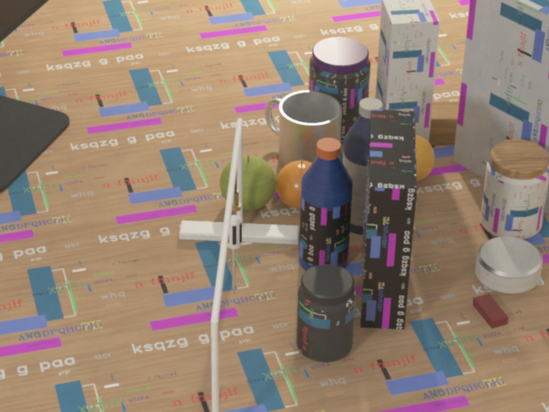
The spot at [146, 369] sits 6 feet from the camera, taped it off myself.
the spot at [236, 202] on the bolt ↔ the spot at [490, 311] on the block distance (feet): 1
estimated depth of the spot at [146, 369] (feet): 6
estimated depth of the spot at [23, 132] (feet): 7
